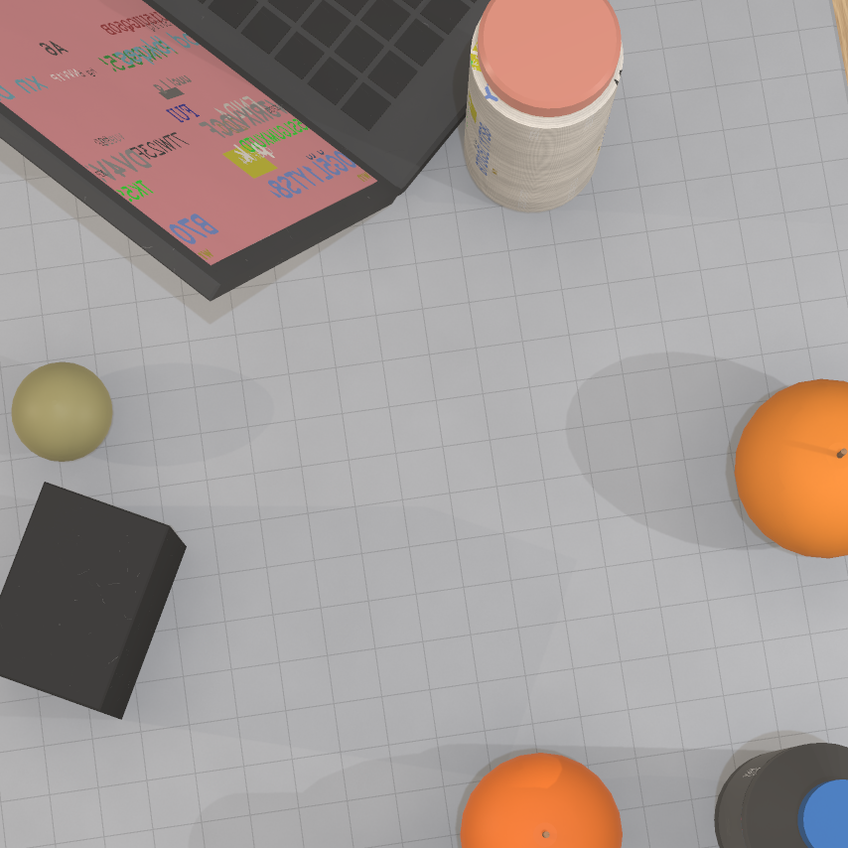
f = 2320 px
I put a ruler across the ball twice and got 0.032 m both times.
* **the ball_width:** 0.032 m.
